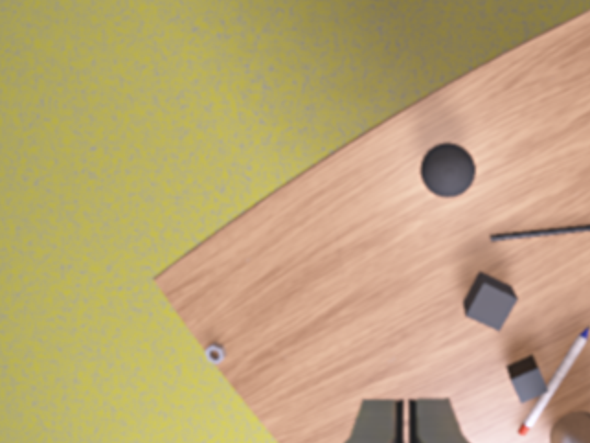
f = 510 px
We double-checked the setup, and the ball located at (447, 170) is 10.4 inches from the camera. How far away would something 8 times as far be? 83.2 inches
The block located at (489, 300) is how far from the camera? 11 inches
